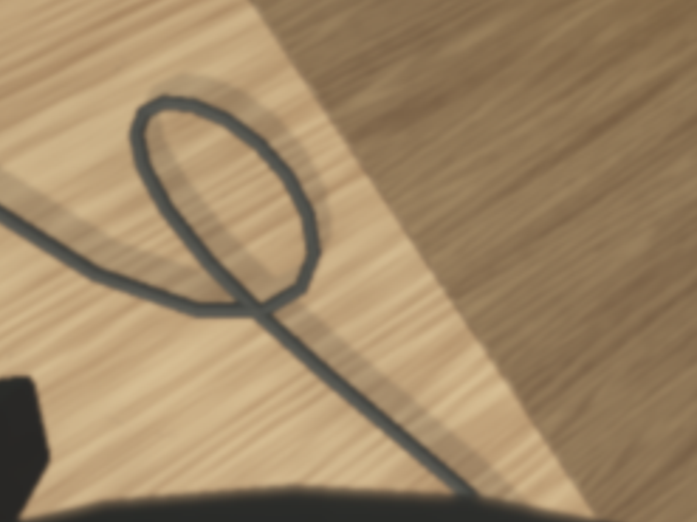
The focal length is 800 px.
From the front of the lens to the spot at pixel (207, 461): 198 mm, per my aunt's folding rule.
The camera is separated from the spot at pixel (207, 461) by 198 mm.
